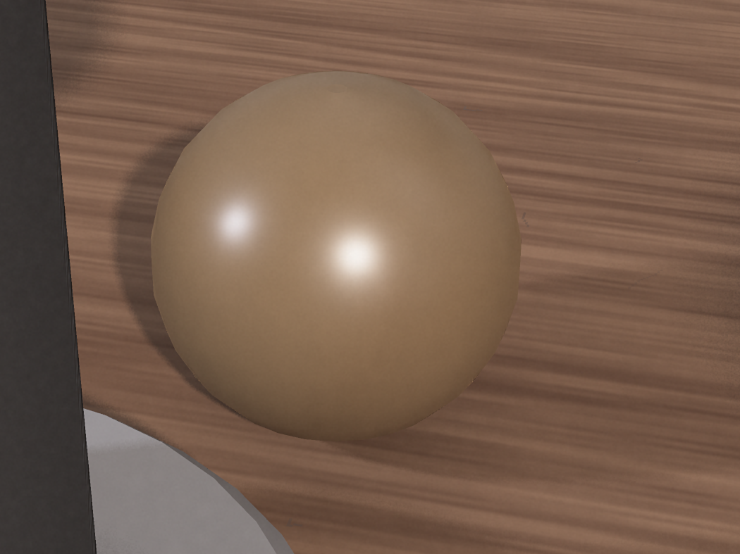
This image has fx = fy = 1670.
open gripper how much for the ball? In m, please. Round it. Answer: 0.06 metres
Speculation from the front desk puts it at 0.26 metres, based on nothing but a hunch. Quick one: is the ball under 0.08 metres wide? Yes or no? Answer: yes
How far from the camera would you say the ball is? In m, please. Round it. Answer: 0.27 metres
